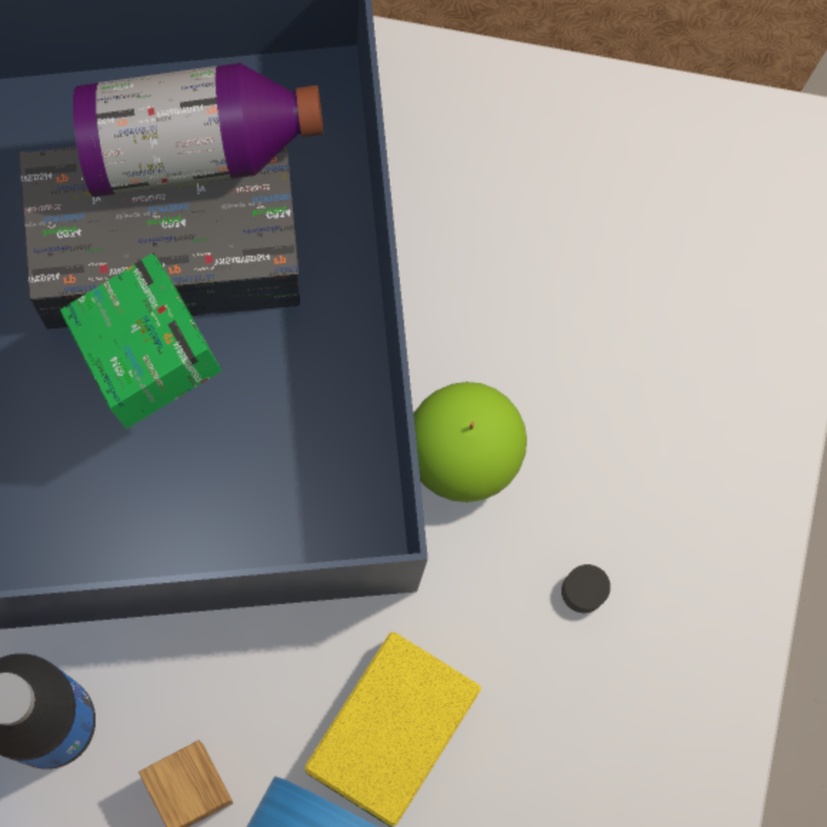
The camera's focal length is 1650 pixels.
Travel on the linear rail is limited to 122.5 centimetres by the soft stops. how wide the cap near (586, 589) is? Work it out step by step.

Depth ≈ 109.6 cm
Opposite edges: (569, 576), (603, 601)
Apparent size = √((603 − 569)² + (601 − 576)²) = 42 px
Actual size = depth × apparent size ÷ focal length = 109.6 × 42 ÷ 1650 = 2.8 cm
